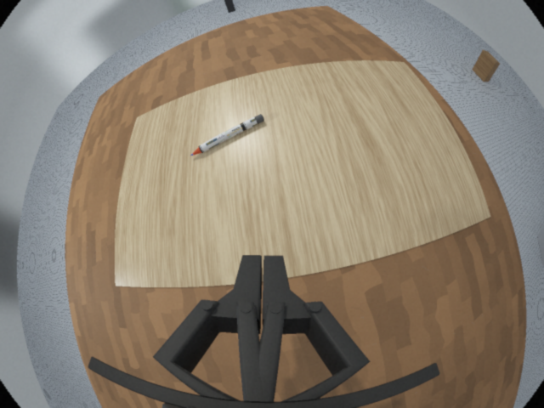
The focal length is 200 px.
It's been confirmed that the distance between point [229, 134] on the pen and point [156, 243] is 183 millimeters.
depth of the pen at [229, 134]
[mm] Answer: About 267 millimeters.
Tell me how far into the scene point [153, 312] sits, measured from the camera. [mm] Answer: About 216 millimeters.
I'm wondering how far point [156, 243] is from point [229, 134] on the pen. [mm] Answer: 183 millimeters.
